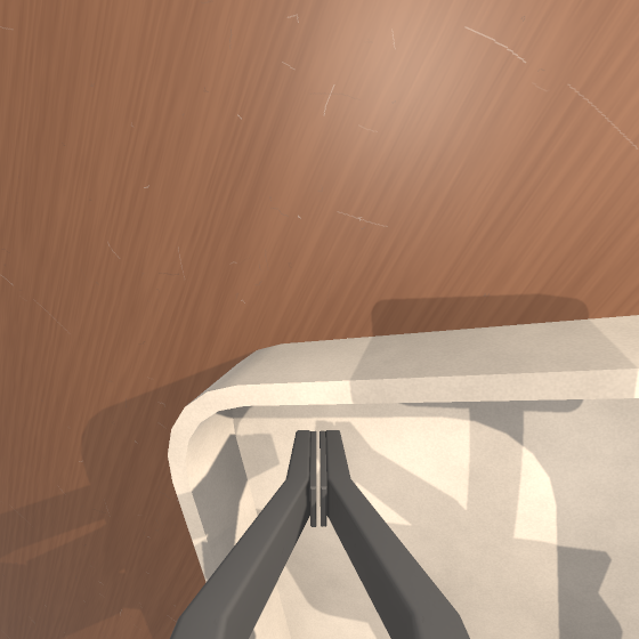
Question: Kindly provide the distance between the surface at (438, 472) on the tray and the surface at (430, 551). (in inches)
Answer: ~1.5 inches.

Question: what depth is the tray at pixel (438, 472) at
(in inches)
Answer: ~5.2 inches.

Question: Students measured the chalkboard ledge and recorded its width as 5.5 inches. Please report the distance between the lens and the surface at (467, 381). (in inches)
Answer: ~3.4 inches.

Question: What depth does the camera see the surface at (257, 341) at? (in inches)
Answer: ~5.6 inches.

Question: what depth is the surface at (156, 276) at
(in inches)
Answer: ~5.8 inches.

